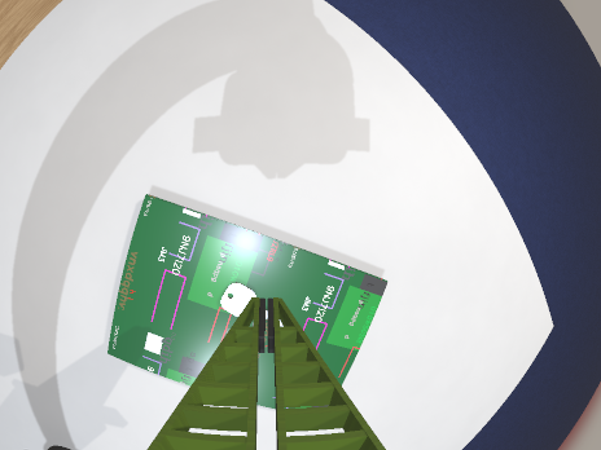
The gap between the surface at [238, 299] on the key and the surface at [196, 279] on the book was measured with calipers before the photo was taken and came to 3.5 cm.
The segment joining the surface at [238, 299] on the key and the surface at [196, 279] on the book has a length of 3.5 cm.
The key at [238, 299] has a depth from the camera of 19.4 cm.
